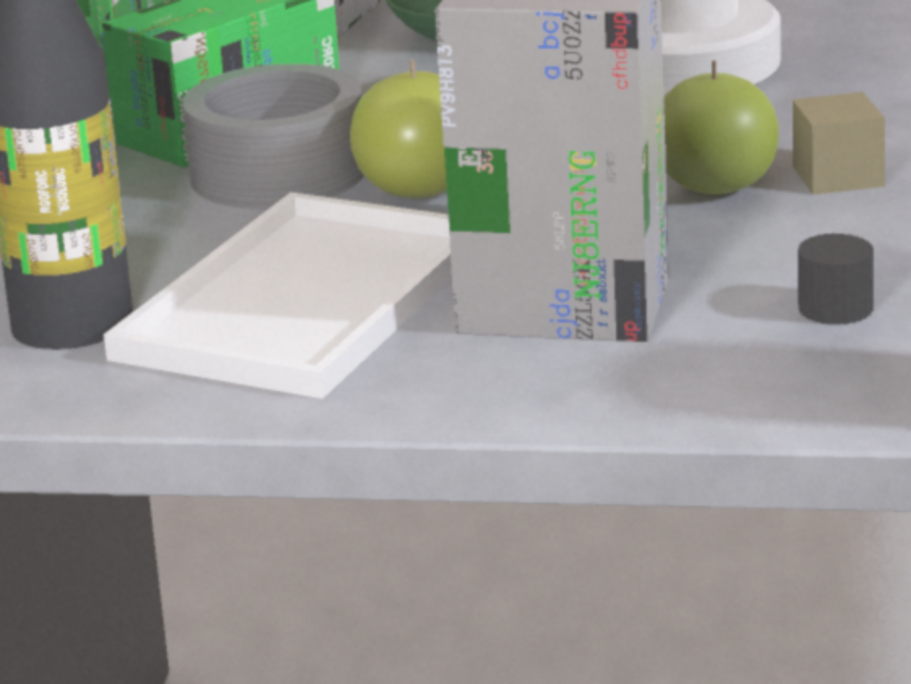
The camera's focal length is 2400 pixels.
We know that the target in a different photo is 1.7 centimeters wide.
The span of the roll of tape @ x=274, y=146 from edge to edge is 9 centimeters.
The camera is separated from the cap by 115 centimeters.
